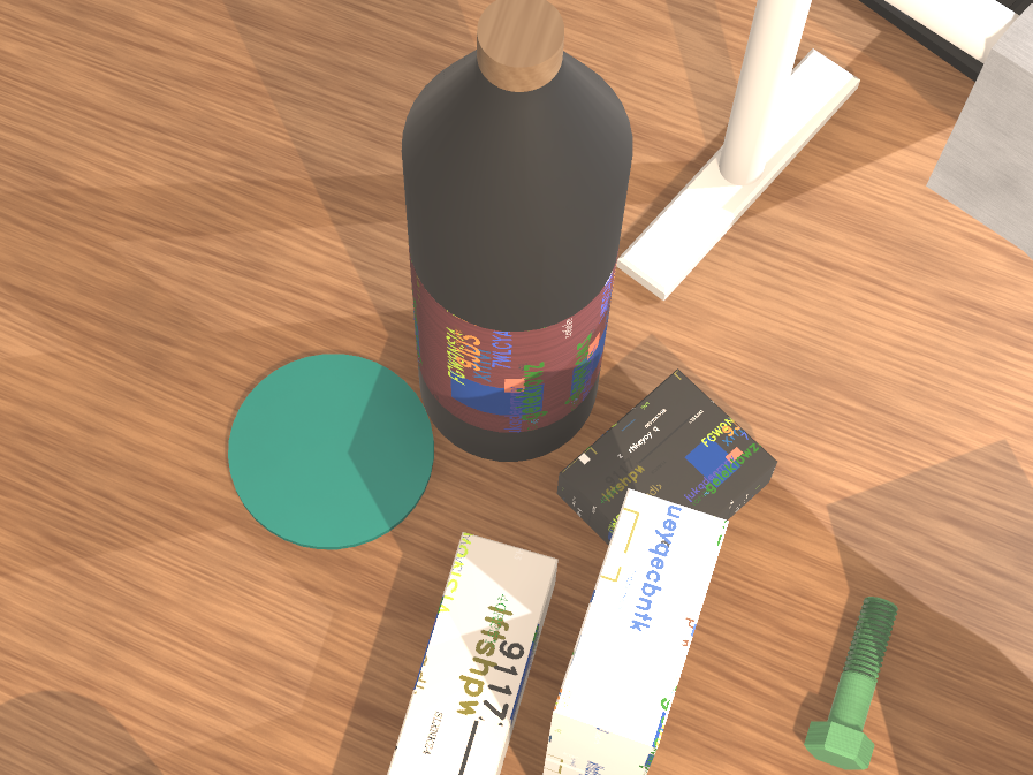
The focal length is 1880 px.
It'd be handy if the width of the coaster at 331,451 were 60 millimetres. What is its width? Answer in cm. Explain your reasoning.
Distance from the camera ≈ 92.0 cm
Opposite edges: (228, 451), (433, 451)
Apparent size = 433 − 228 = 205 px
Physical size = distance from the camera × apparent size ÷ focal length = 92.0 × 205 ÷ 1880 = 10.0 cm
